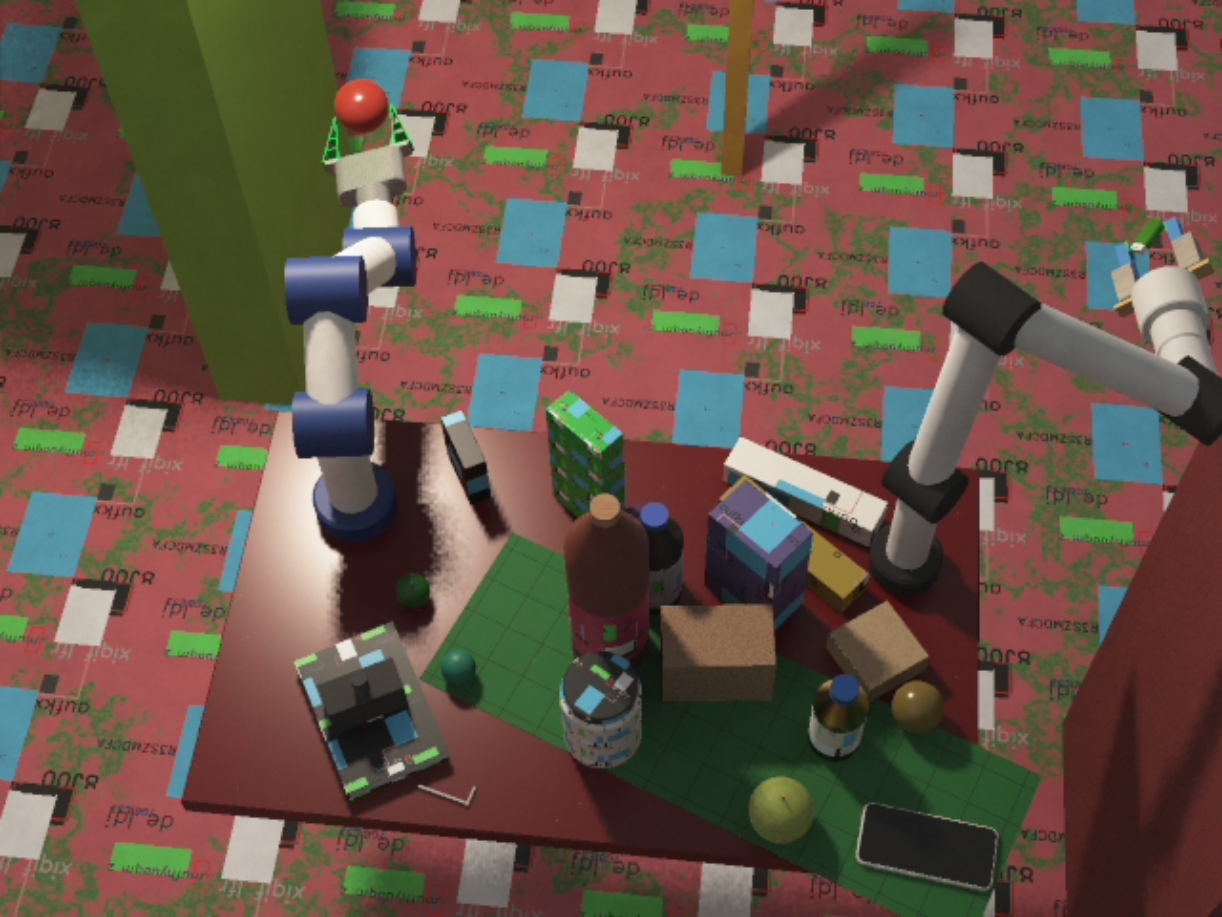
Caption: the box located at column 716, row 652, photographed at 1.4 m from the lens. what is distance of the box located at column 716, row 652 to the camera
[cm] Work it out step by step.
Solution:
Depth ≈ 140.0 cm (from the question)
Answer: 140.0 cm
